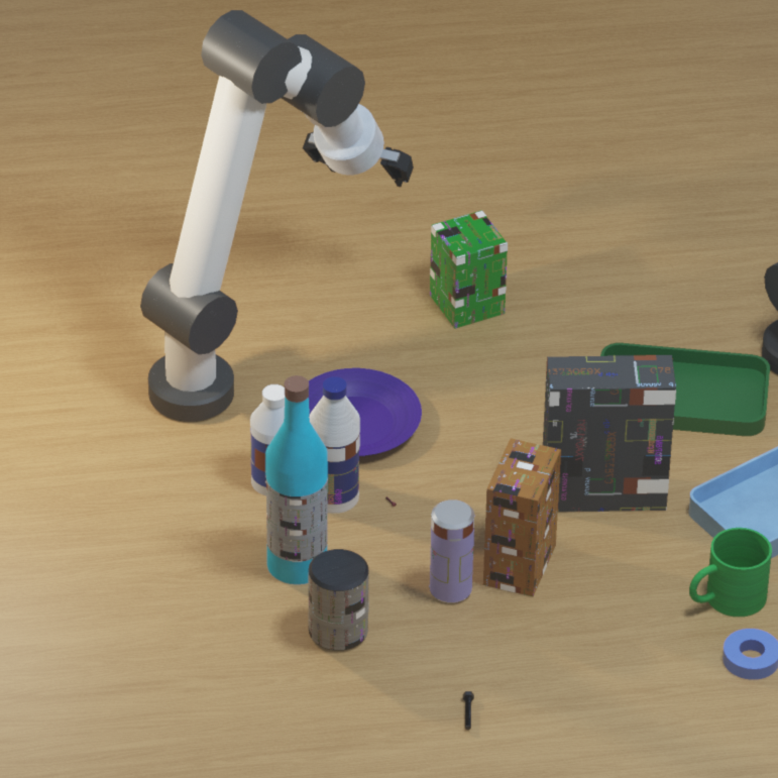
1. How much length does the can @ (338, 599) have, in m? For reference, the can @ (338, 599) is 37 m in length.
37 m can't be right. It looks like about 0.13 m.
